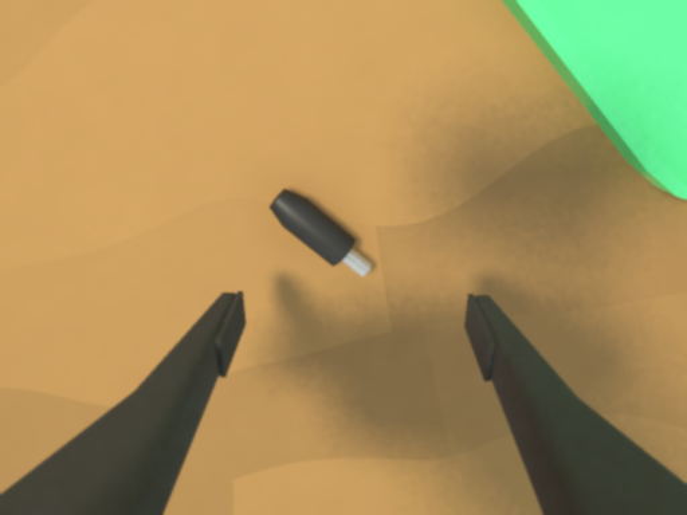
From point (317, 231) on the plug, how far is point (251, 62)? 0.053 meters
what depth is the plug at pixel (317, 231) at 0.152 meters
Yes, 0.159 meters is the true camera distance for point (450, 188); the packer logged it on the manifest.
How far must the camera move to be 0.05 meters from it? 0.109 meters
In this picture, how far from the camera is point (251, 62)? 0.142 meters
